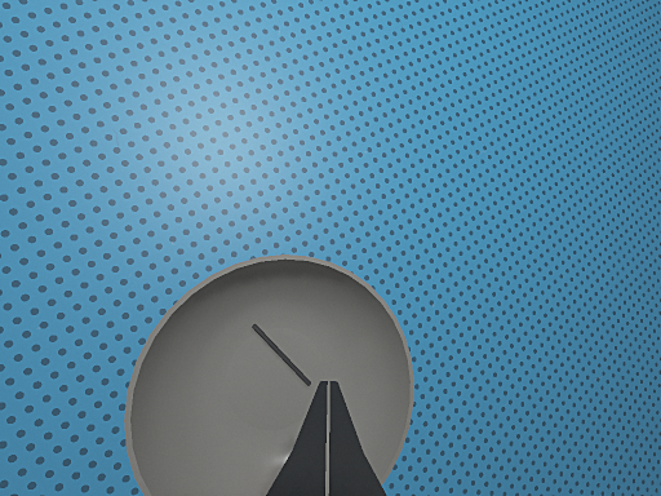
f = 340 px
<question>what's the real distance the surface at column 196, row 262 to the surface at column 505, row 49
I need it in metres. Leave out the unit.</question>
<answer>0.362</answer>
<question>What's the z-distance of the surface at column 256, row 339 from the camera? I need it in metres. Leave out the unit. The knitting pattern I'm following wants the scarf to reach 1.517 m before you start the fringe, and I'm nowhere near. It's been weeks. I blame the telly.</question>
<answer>0.247</answer>
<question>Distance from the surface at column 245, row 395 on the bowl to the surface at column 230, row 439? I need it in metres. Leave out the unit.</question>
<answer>0.029</answer>
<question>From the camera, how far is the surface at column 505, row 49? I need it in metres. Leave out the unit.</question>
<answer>0.347</answer>
